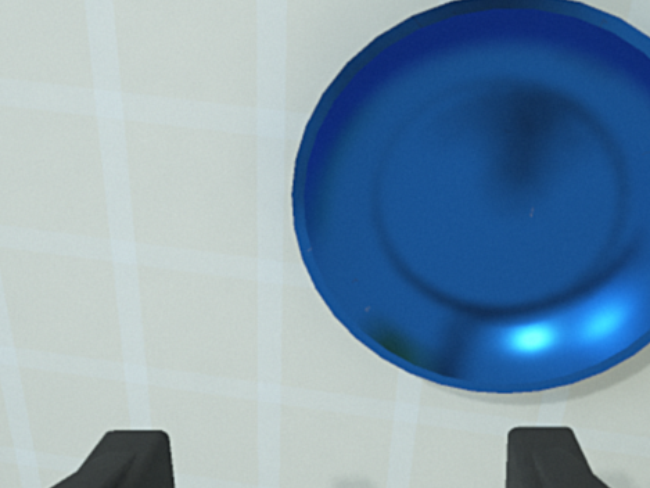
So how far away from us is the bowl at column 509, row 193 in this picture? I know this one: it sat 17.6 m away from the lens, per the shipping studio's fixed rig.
I think there's been a mix-up: it looks like 17.6 centimeters, not 17.6 m.
